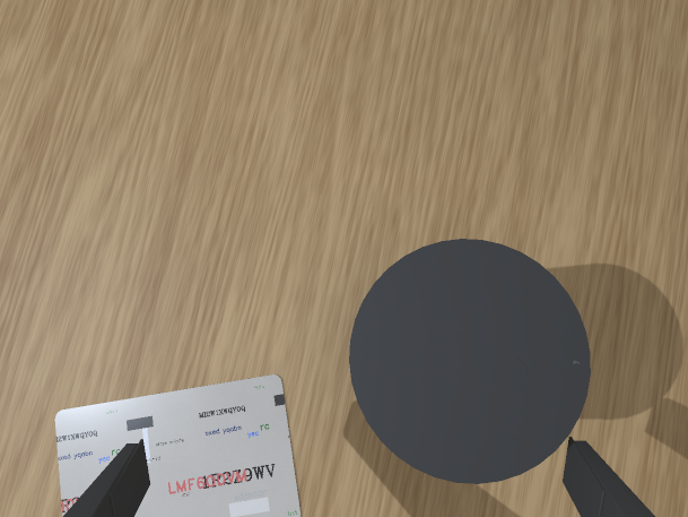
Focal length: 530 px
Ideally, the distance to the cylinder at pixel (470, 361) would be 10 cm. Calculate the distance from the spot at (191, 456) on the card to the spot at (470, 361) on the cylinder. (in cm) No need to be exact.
13 cm
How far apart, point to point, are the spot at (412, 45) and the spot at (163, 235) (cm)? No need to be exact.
13 cm
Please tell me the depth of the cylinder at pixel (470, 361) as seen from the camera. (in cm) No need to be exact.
11 cm
